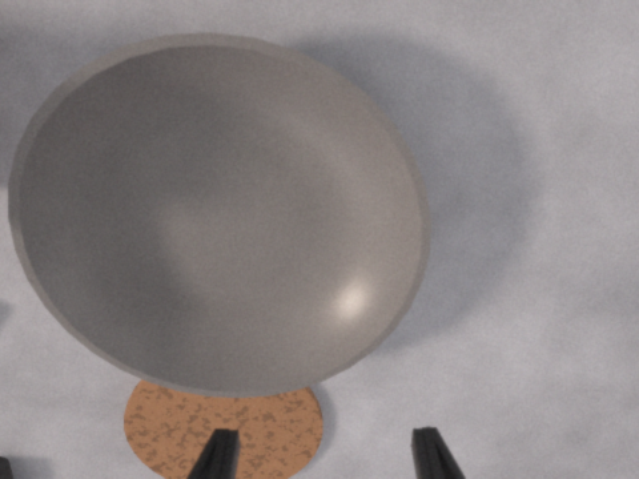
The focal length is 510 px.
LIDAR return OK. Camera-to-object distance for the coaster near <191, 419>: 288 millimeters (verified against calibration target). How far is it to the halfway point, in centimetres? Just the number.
14.4
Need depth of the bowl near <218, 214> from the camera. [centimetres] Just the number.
22.6
